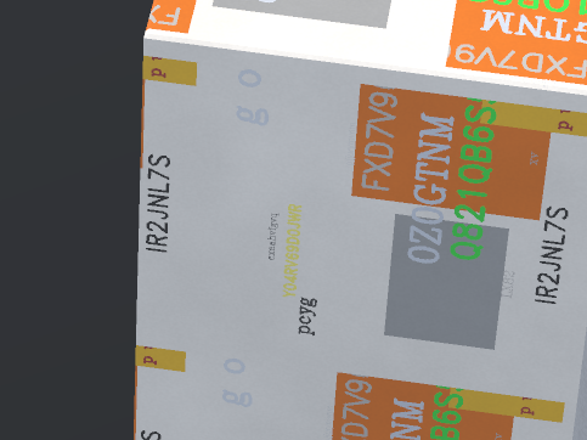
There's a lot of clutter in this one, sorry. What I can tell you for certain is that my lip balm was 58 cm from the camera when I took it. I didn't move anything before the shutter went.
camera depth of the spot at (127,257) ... 141 cm
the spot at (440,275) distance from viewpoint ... 83 cm
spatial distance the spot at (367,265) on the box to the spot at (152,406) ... 8 cm
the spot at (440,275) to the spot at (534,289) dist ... 2 cm
